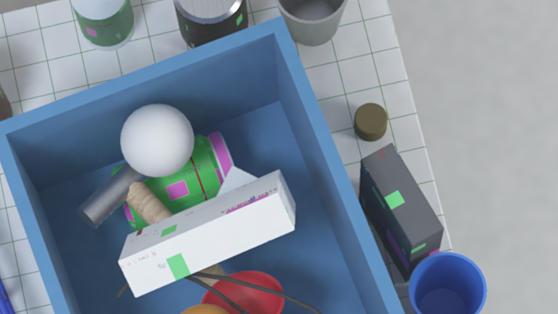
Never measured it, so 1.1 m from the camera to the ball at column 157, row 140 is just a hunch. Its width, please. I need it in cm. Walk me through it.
Depth ≈ 196.4 cm
Endpoints: (120, 140), (193, 140)
Size in pixels = 193 - 120 = 73 px
Focal length ≈ 2040 px
Real size = depth · size in pixels / focal length = 196.4 · 73 / 2040 = 7.0 cm
